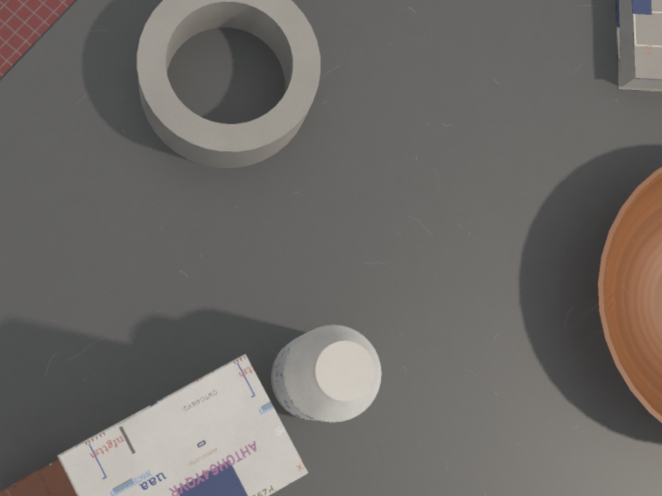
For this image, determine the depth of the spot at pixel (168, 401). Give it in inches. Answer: 20.6in
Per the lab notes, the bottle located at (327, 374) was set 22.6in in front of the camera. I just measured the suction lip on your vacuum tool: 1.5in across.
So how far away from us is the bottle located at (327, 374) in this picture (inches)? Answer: 22.6in
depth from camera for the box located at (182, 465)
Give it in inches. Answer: 20.5in
